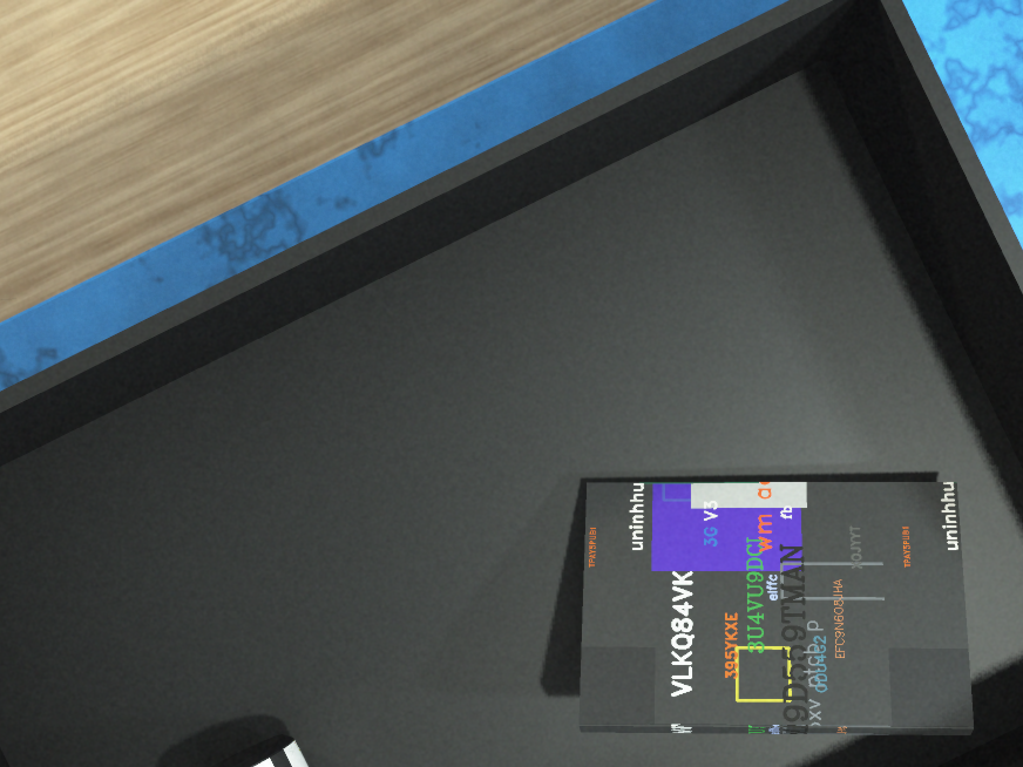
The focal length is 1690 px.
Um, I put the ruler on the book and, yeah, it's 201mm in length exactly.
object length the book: 201mm
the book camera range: 897mm
